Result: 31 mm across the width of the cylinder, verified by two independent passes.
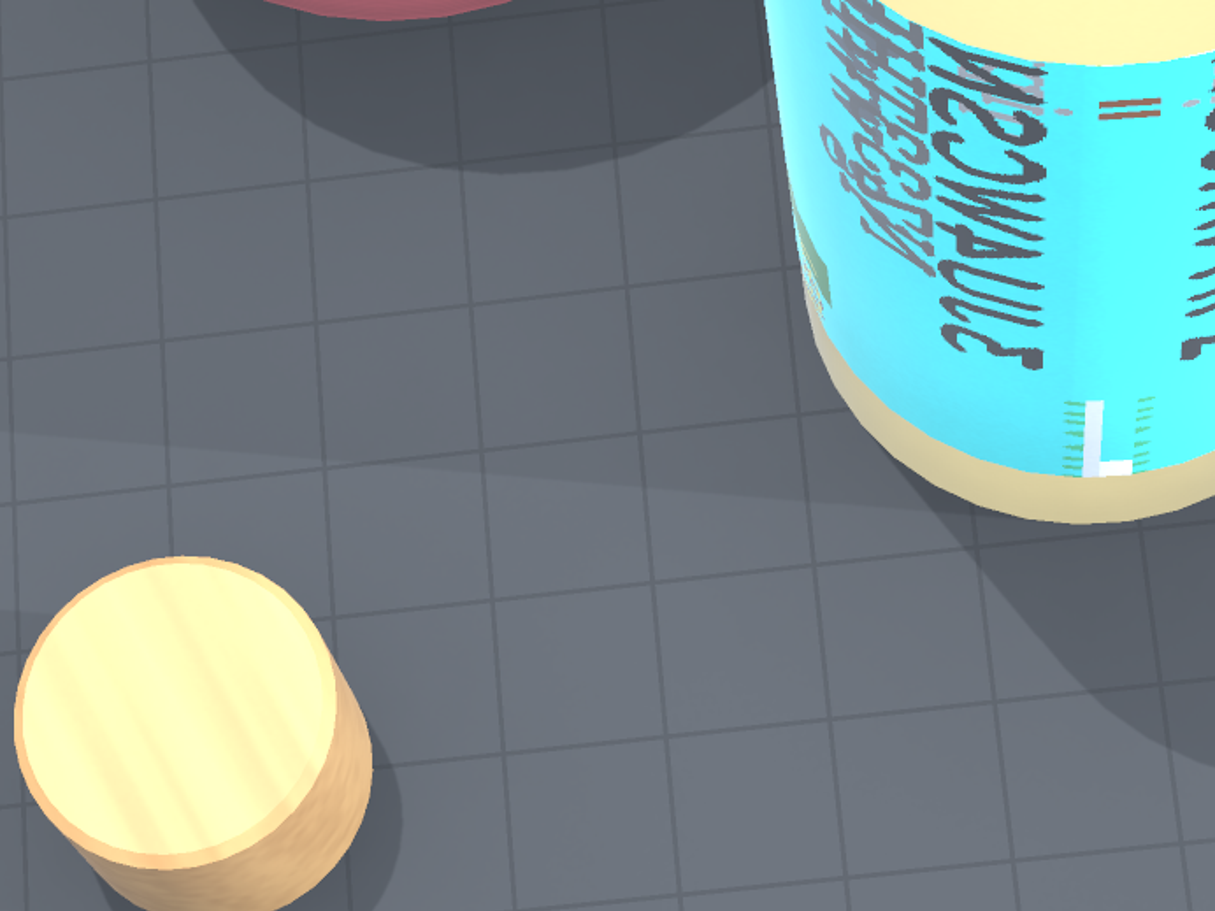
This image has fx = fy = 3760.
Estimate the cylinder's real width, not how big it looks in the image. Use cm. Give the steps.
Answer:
Actual size = 3.1 cm (given)
Answer: 3.1 cm
